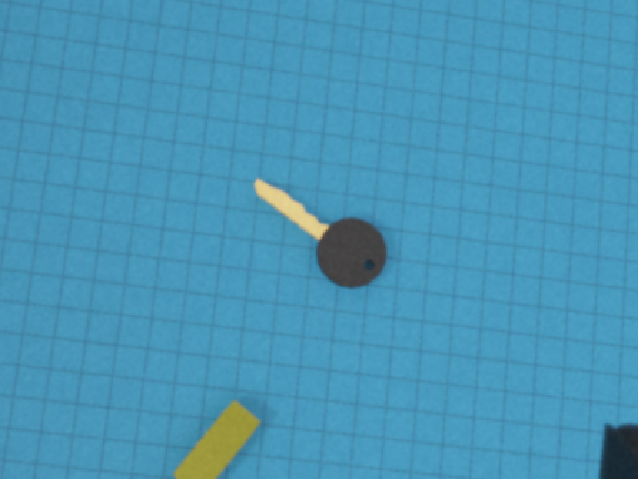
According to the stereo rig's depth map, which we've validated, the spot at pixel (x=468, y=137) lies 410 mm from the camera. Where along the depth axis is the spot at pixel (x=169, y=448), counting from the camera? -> 360 mm
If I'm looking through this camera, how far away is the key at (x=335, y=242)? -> 386 mm
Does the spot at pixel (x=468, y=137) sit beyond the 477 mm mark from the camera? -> no
